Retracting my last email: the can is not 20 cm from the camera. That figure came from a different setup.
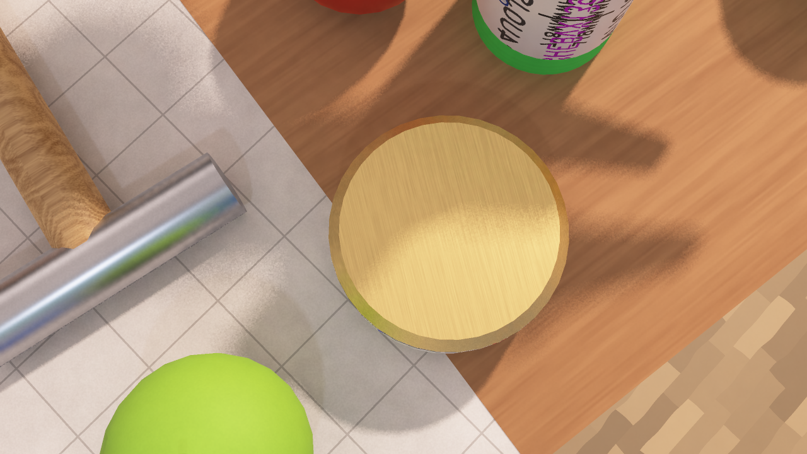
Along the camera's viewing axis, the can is 25.5 cm out.
